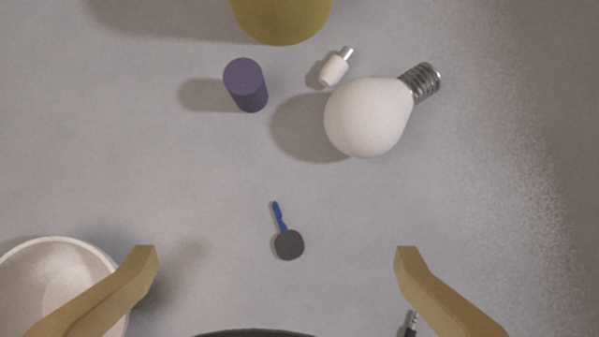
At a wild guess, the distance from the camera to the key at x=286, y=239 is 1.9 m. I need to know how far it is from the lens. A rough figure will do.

0.27 m

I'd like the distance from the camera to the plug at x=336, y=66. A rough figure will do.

0.28 m

